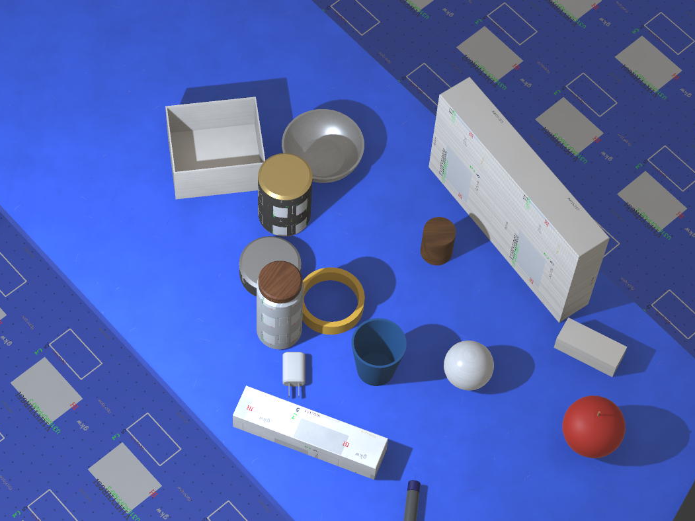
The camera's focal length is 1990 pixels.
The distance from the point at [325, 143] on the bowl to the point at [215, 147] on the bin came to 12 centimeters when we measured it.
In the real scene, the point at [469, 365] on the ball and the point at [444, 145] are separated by 25 centimeters, point to point.
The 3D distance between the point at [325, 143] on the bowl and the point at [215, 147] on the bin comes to 12 centimeters.
